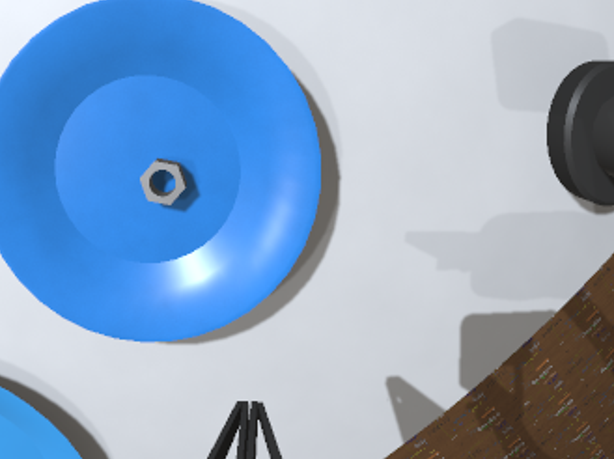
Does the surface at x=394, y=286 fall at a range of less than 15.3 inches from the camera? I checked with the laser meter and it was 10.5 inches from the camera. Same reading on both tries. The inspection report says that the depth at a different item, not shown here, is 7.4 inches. yes
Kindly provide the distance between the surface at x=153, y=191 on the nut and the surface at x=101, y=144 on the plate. 1.4 inches
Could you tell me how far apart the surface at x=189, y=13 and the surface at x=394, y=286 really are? 7 inches
